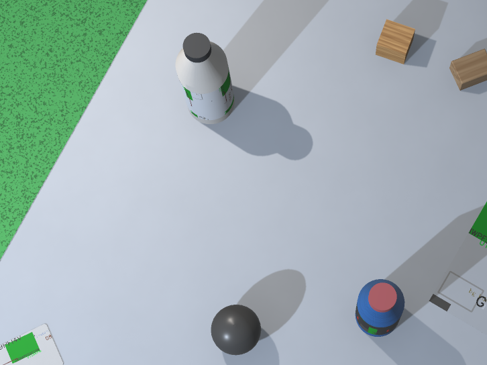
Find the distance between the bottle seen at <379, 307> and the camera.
122 centimeters
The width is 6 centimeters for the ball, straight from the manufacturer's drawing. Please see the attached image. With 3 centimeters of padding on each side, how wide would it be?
12 centimeters
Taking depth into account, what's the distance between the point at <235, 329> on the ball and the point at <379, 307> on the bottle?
18 centimeters
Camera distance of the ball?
137 centimeters
